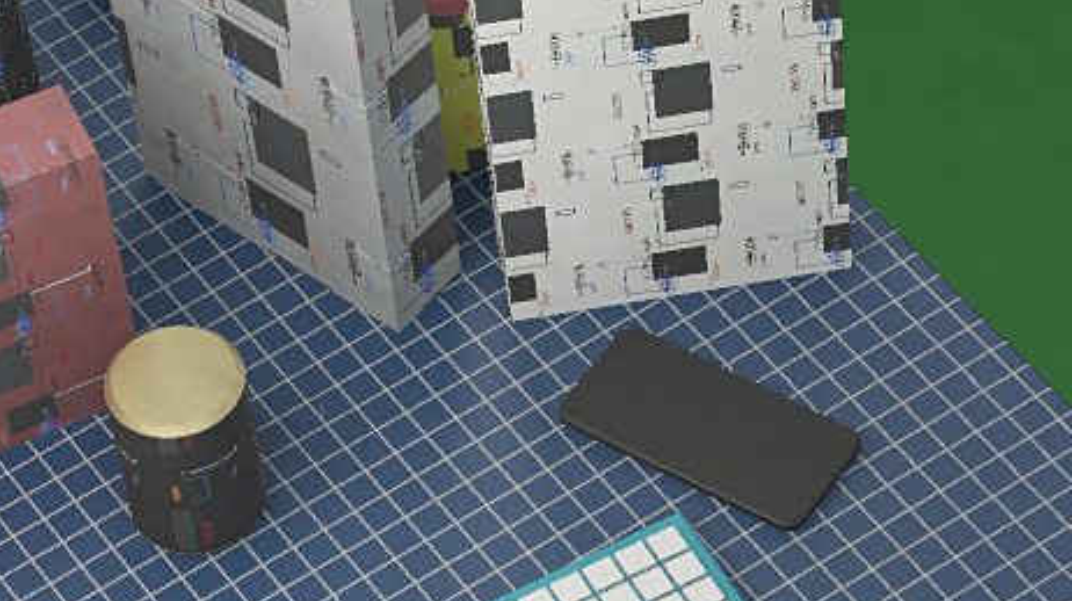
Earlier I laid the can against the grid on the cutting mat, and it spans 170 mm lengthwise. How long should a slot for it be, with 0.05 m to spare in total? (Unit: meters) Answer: 0.22
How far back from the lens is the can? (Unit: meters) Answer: 3.62
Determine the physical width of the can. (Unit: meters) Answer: 0.1
